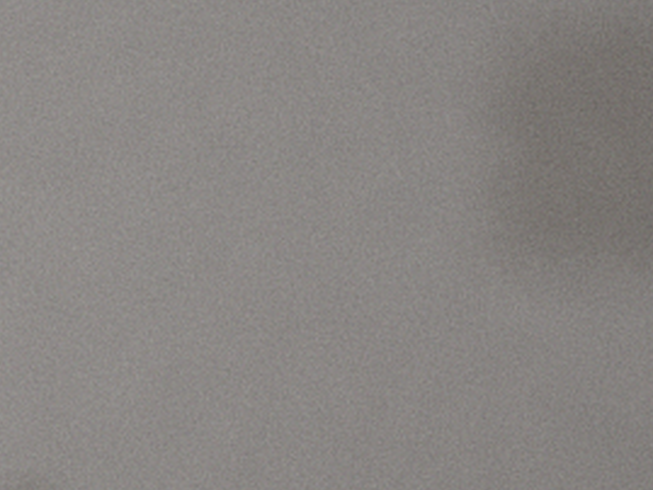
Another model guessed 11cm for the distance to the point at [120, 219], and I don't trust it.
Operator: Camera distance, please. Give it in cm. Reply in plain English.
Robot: About 17.5cm.
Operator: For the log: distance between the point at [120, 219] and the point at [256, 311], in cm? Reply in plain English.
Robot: Approximately 2.5cm.
